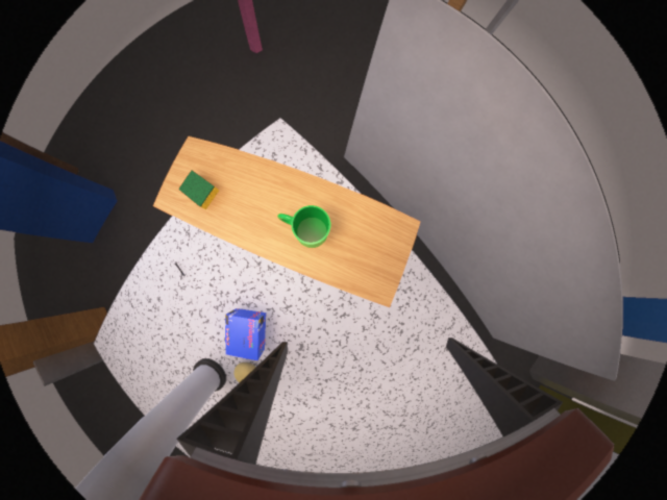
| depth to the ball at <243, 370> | 39.4cm |
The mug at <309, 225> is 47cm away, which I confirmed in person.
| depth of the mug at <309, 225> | 47cm |
